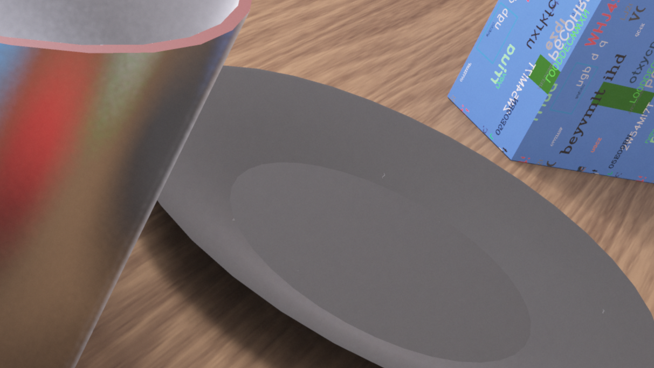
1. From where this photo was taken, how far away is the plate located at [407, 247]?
53.8 centimetres
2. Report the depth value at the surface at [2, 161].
27.9 centimetres
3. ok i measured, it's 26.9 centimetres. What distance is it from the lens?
26.9 centimetres
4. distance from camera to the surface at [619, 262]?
60.8 centimetres
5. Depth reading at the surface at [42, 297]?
30.4 centimetres
